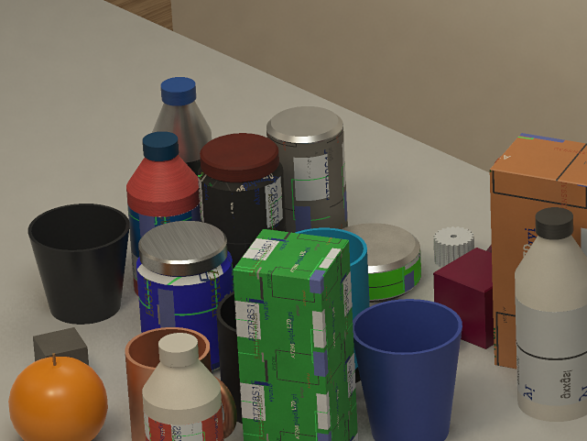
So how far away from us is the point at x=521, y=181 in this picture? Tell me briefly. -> 3.03 m from the camera.
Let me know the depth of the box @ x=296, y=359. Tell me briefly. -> Depth: 2.91 m.
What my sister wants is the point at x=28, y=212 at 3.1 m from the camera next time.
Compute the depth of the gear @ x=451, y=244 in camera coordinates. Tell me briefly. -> 3.26 m, roughly.
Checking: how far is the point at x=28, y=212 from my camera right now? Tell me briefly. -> 3.4 m.
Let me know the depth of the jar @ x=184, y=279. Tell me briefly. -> Roughly 3.08 m from the viewpoint.
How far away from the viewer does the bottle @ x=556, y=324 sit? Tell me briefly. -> The depth is 3 m.
